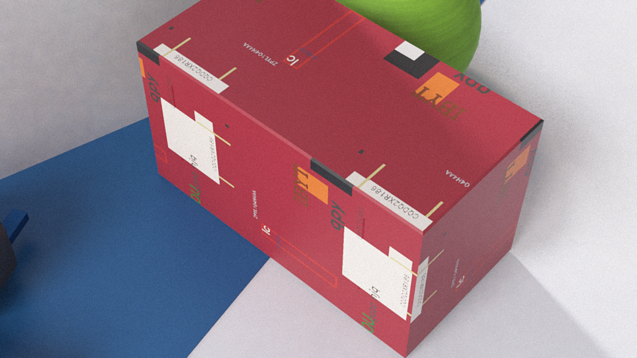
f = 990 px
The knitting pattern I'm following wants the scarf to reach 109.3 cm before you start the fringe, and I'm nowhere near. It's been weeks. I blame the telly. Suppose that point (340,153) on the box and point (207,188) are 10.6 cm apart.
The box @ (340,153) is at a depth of 40.5 cm.
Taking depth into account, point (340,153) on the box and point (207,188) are 10.6 cm apart.
